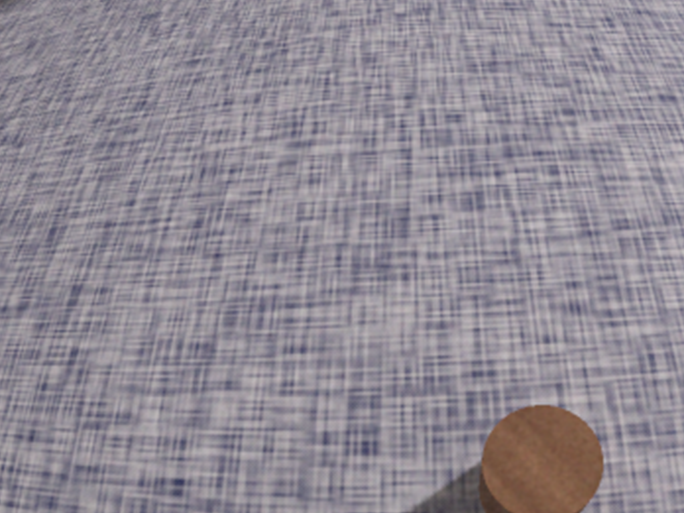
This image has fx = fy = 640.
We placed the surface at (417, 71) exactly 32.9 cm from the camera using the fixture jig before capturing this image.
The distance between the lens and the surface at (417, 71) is 32.9 cm.
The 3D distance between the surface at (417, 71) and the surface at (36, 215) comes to 21.7 cm.
